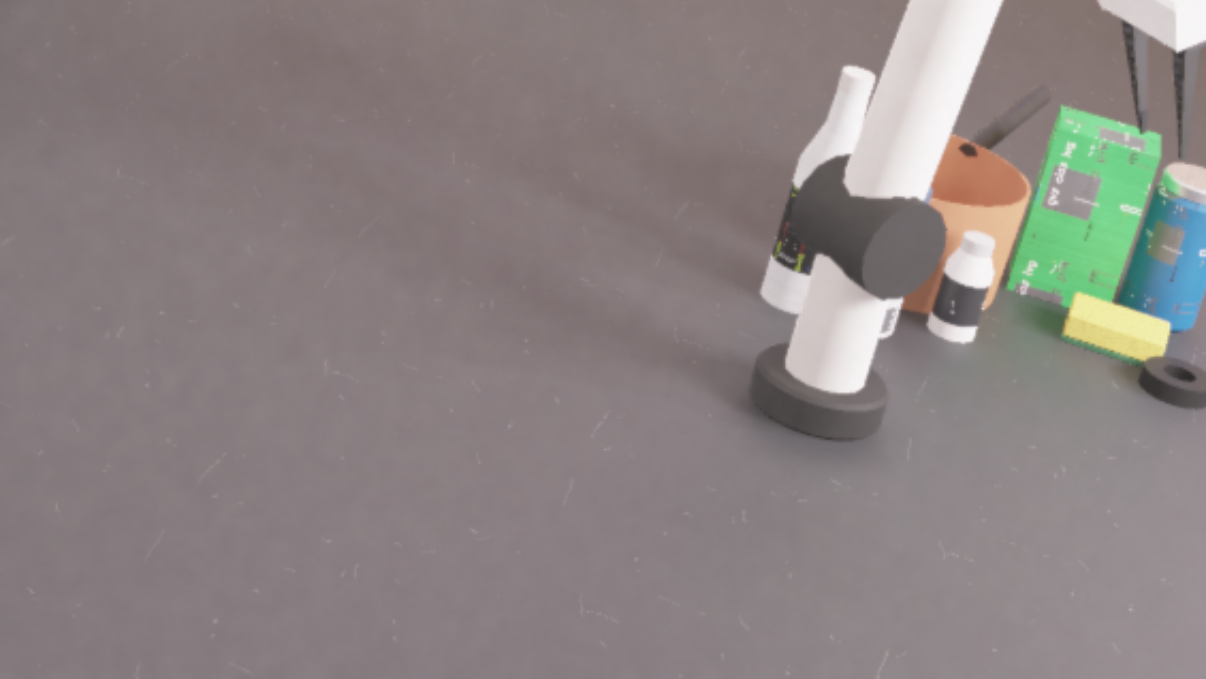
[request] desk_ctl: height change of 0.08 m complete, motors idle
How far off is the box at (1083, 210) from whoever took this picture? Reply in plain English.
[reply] Roughly 2.98 m.
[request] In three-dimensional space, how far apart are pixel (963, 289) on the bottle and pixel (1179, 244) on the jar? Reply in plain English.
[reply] Around 0.26 m.
